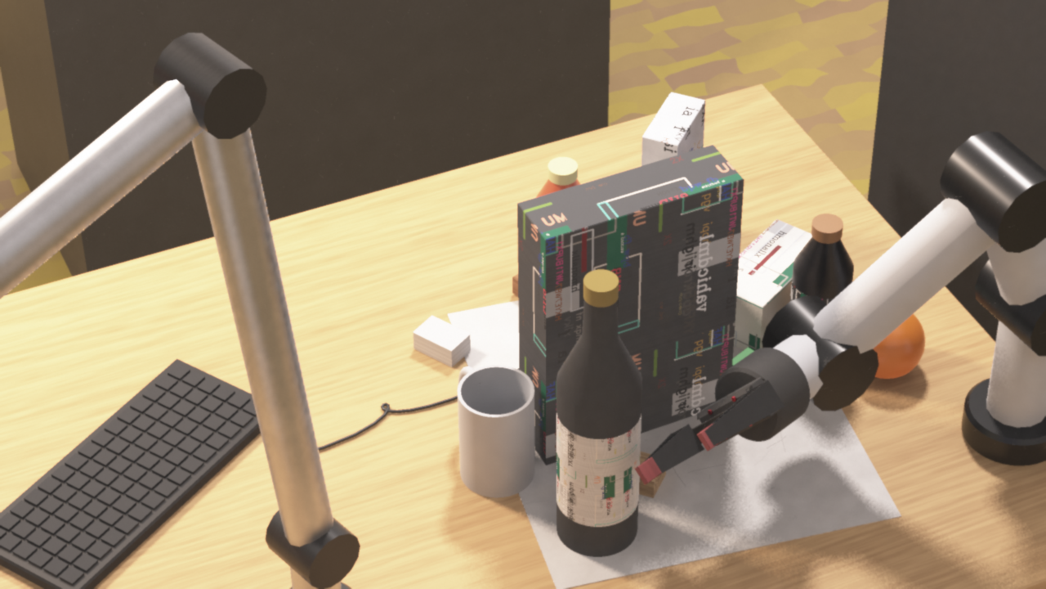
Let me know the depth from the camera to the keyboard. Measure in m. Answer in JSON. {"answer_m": 2.33}
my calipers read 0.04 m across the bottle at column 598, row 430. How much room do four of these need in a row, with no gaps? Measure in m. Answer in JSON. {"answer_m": 0.16}
